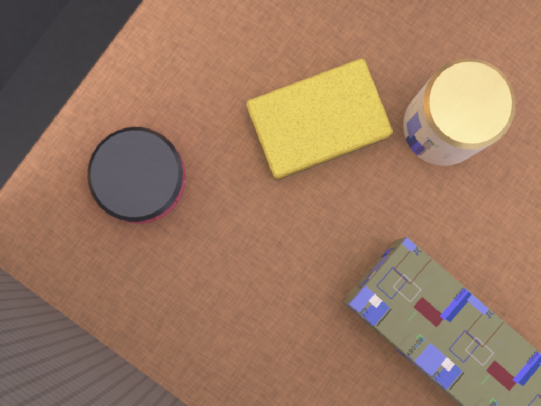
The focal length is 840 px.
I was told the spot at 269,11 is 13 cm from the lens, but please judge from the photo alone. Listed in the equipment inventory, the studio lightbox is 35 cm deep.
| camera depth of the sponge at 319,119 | 75 cm |
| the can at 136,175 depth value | 74 cm |
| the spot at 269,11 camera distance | 79 cm |
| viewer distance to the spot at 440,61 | 78 cm |
